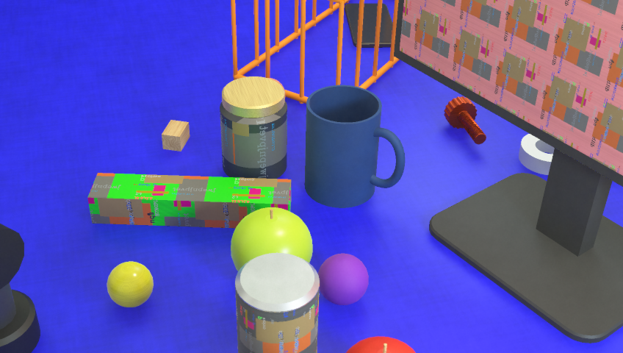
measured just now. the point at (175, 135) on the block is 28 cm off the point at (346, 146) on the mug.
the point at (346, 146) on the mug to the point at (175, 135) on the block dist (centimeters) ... 28
